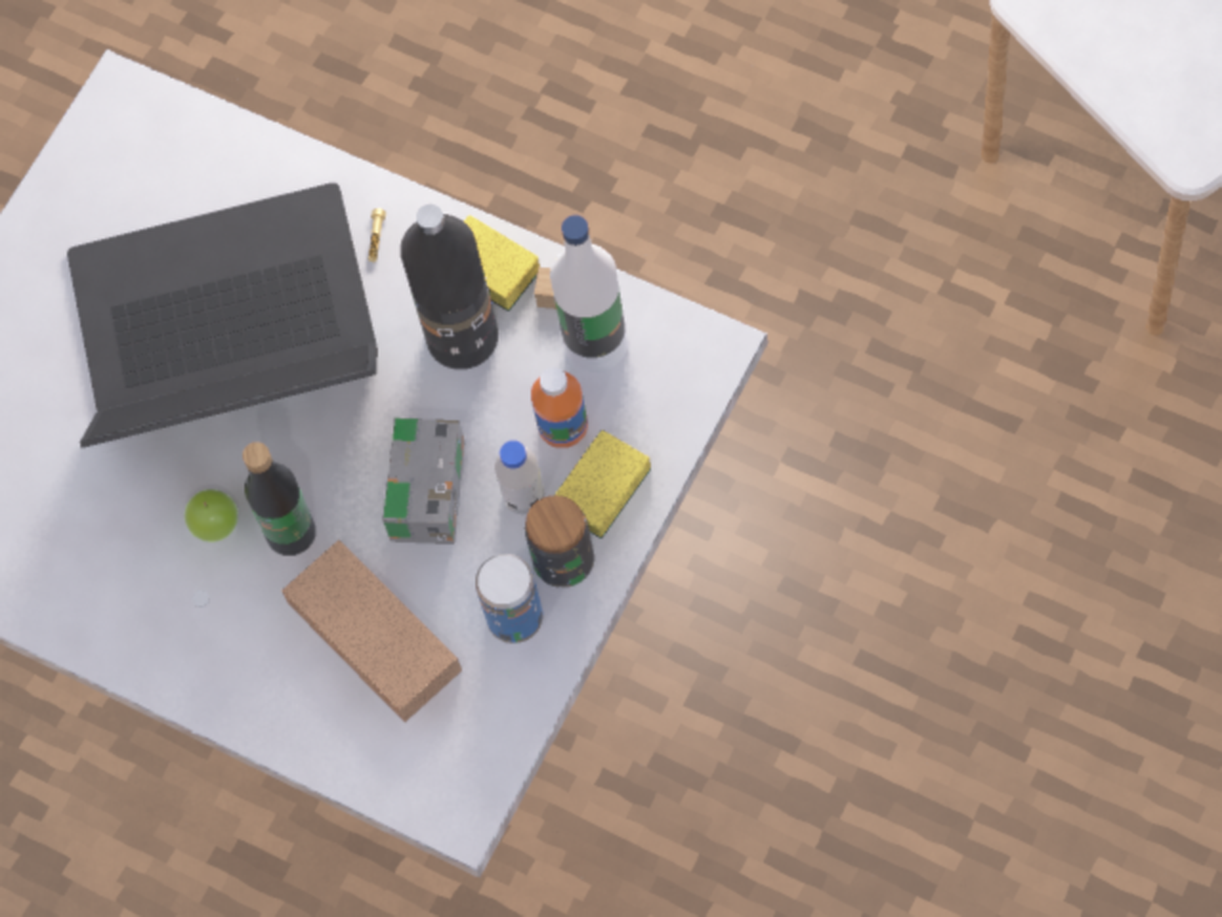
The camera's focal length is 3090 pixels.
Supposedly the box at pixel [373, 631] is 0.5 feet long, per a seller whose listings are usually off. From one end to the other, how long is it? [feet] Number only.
0.7
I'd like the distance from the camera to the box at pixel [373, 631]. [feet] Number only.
11.6
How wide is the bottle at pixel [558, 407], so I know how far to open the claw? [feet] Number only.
0.2
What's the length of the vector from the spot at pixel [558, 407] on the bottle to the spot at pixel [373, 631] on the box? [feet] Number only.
1.1
